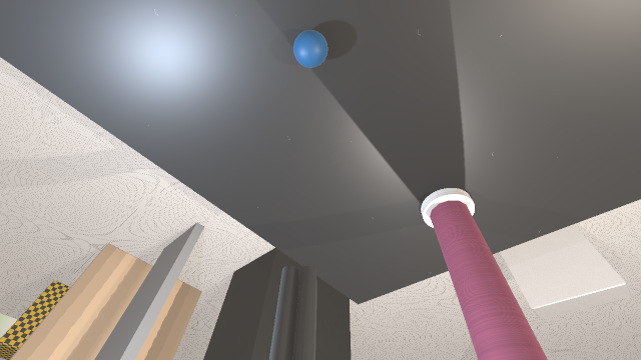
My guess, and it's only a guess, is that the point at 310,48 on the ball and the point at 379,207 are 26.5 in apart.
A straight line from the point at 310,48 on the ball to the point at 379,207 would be 12.5 in long.
